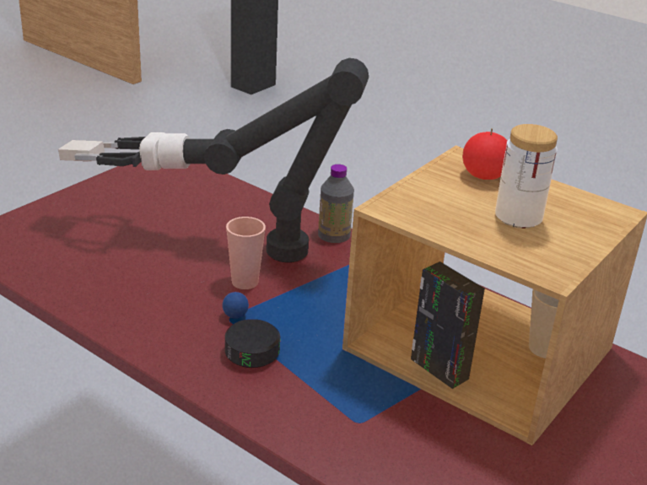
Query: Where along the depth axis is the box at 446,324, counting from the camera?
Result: 133 cm
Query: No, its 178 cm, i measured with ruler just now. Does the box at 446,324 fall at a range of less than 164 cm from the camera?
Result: No
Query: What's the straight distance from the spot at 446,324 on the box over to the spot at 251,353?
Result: 39 cm
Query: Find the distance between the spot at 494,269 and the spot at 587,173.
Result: 368 cm
